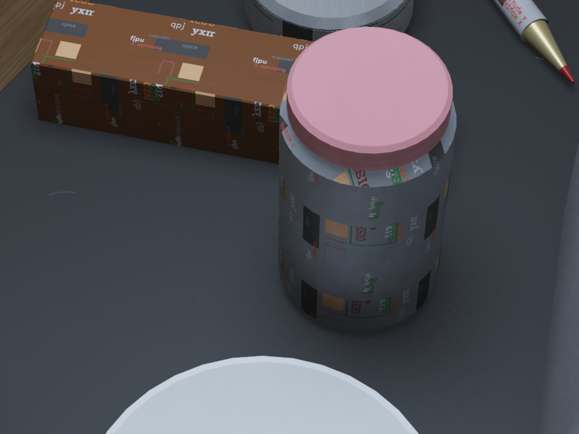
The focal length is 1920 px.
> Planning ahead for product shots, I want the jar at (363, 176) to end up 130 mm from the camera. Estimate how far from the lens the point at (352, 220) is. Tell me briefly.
Roughly 786 mm.
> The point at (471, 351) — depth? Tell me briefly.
The depth is 853 mm.
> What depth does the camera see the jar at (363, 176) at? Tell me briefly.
Roughly 767 mm from the viewpoint.
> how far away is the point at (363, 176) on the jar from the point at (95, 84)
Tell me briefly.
Close to 182 mm.
